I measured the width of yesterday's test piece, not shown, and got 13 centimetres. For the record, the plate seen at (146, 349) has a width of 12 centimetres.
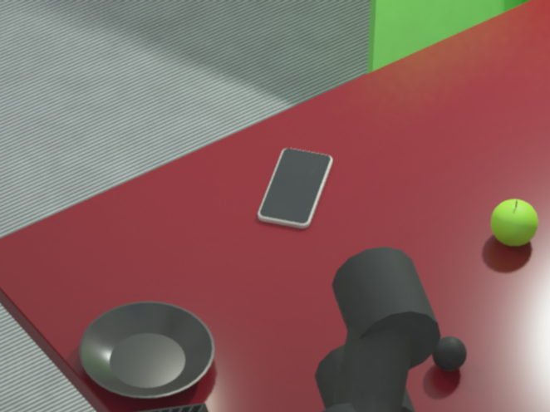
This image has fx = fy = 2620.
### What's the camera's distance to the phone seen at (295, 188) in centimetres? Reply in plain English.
It's 251 centimetres away.

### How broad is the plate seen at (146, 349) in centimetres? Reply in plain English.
The stated value is 12 centimetres.

